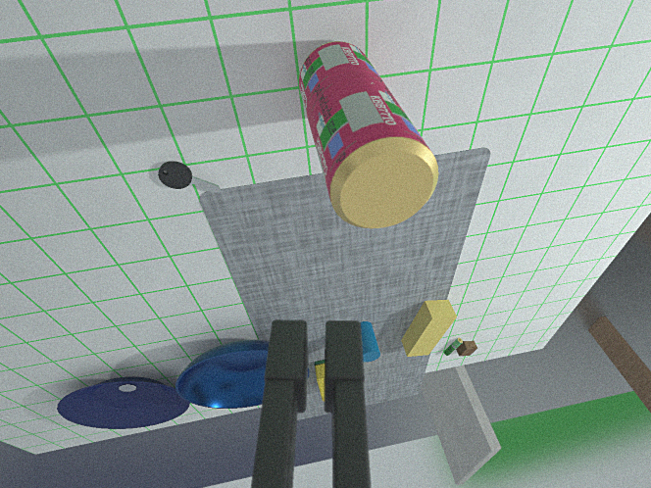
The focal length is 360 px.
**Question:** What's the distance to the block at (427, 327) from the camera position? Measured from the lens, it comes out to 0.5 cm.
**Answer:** It looks closer to 0.496 metres, so I'd double-check that 0.5 cm.

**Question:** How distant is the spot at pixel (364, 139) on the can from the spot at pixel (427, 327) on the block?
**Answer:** Roughly 0.398 metres.

